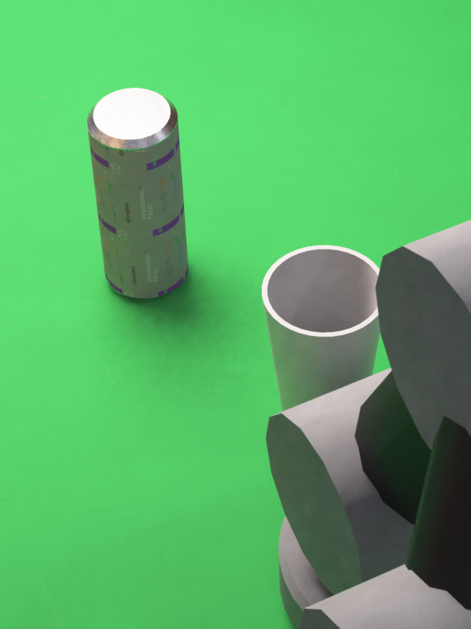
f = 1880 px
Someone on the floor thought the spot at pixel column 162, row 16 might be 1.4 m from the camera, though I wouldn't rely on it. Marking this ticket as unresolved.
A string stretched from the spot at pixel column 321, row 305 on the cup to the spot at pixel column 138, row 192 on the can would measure 0.13 m.
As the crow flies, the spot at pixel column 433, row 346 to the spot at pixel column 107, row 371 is 0.45 m.
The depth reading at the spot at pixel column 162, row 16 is 1.37 m.
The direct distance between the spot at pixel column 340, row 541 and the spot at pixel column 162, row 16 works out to 0.57 m.
